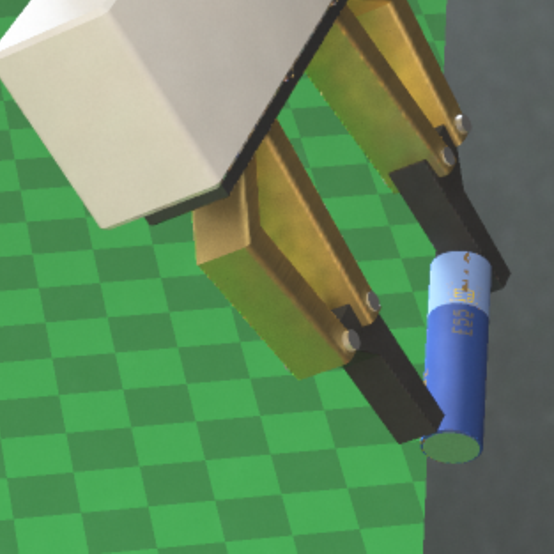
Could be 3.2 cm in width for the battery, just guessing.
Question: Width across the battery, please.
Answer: 1.4 cm

